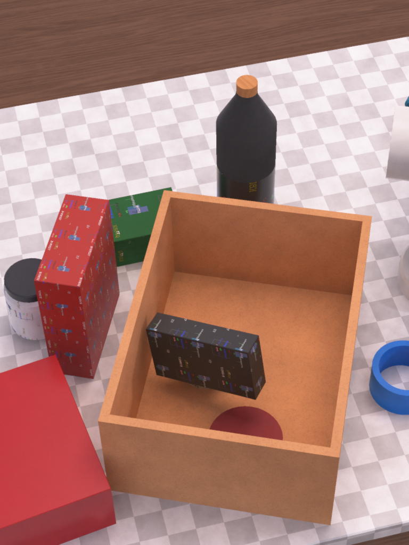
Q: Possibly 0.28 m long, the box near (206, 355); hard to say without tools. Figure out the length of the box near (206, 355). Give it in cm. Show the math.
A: Depth ≈ 168.0 cm
Endpoints: (148, 340), (263, 369)
Apparent size = √((263 - 148)² + (369 - 340)²) = 119 px
Focal length ≈ 1240 px
Physical size = depth × apparent size / focal length = 168.0 × 119 / 1240 = 16.1 cm
